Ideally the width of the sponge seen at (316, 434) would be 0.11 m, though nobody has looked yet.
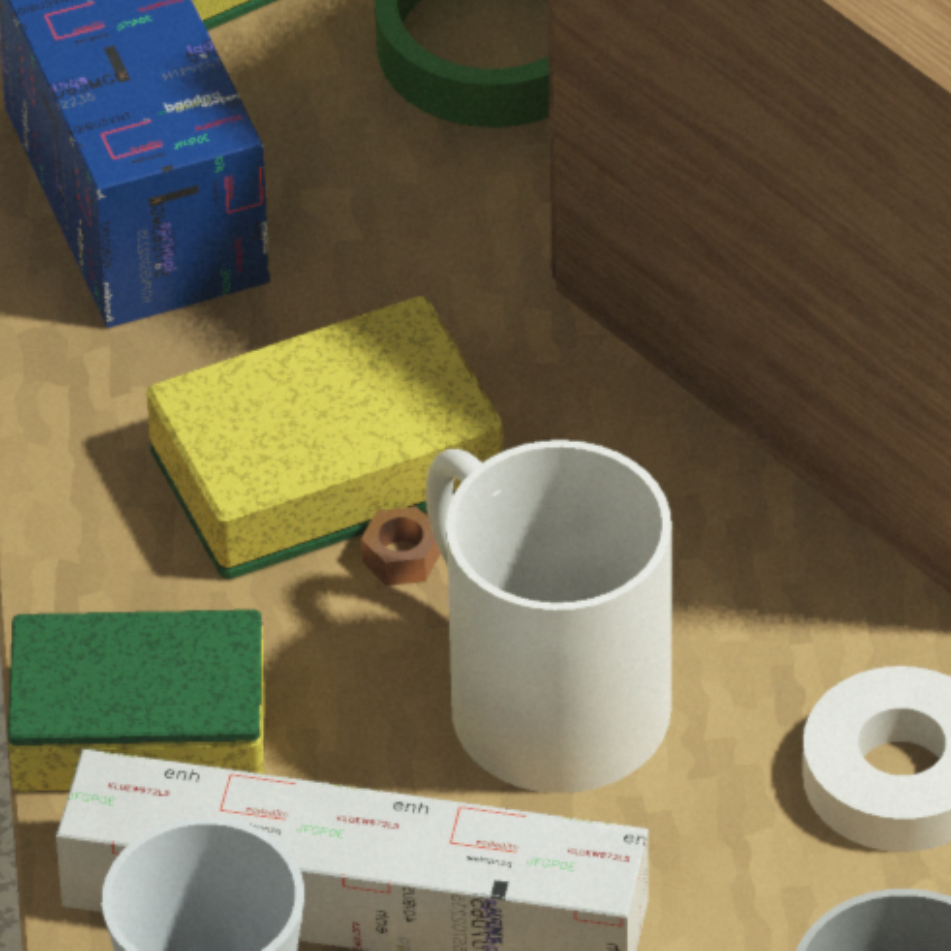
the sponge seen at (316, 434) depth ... 2.98 m
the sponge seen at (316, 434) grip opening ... 0.08 m
